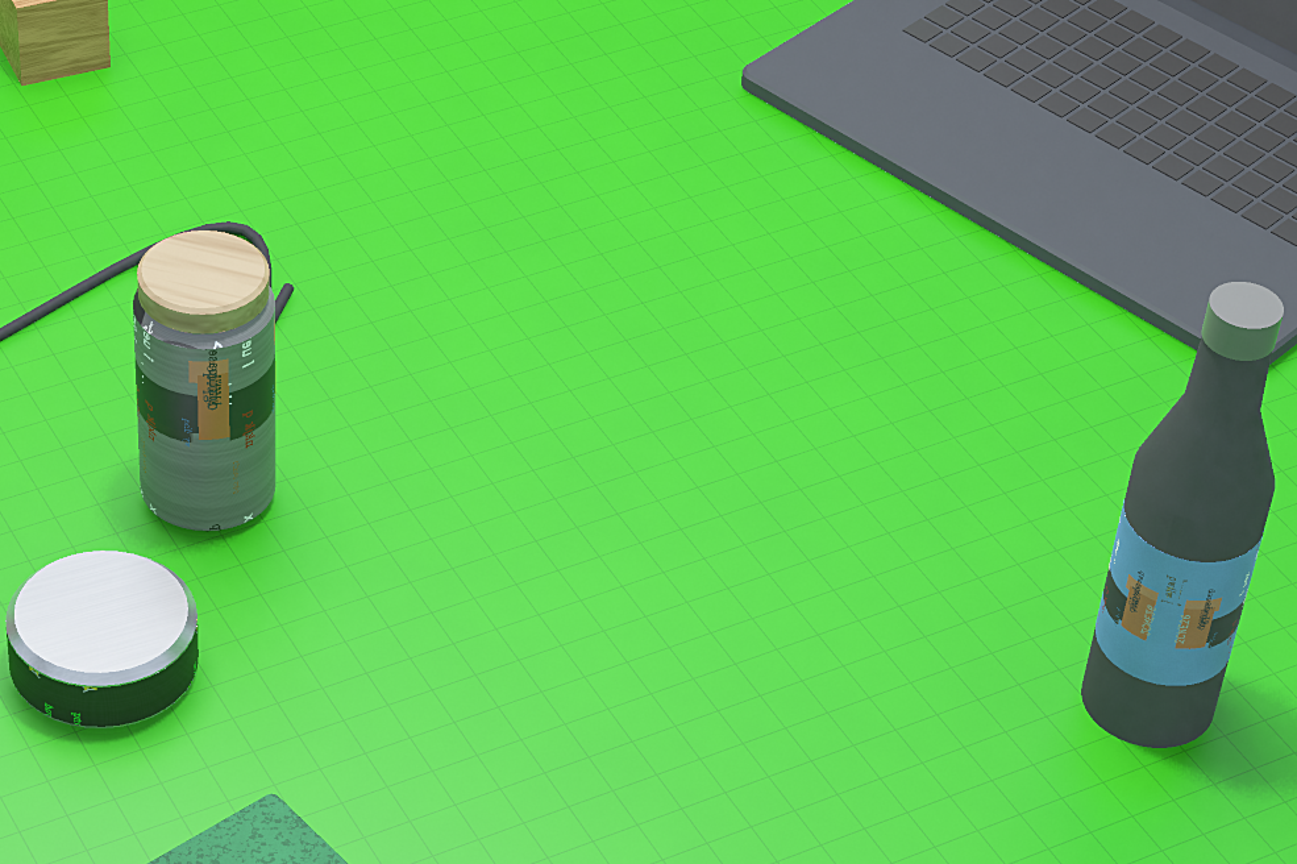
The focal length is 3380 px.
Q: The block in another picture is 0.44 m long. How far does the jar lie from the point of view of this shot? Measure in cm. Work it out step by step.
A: Actual size ~ 14.4 cm
Edges: (203, 231), (205, 530)
Apparent size = sqrt((205 - 203)**2 + (530 - 231)**2) = 299 px
Depth = focal length * actual size / apparent size = 3380 * 14.4 / 299 = 162.8 cm
